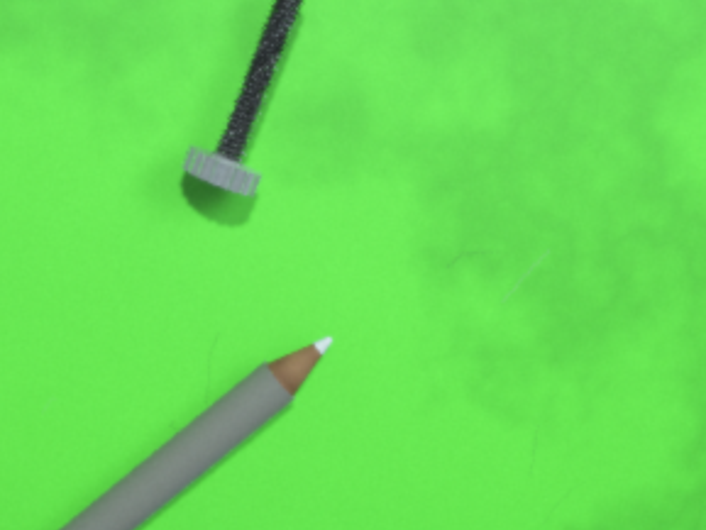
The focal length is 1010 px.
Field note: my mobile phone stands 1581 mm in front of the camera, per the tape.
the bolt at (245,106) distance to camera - 149 mm
